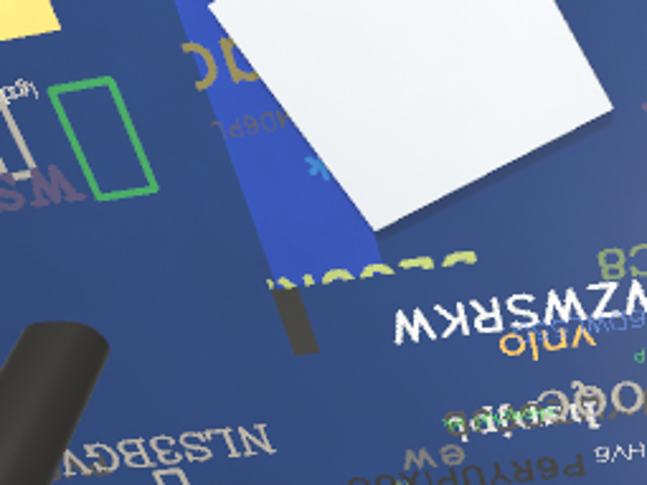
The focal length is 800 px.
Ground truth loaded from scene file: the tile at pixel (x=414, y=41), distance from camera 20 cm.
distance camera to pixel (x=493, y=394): 26 cm
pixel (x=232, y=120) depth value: 22.7 cm
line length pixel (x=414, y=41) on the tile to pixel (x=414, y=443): 14.3 cm
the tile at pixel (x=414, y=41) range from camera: 20 cm
